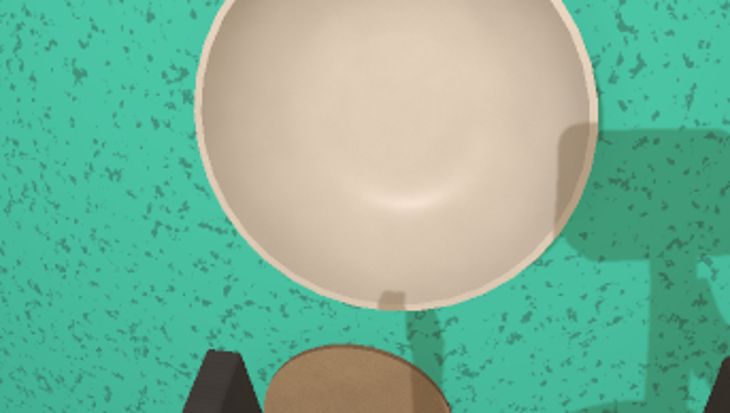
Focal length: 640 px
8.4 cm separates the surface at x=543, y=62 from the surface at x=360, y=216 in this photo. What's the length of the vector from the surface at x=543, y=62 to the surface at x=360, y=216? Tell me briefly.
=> I get 8.4 cm.
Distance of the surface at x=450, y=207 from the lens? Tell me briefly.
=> The camera is 22.5 cm from the surface at x=450, y=207.
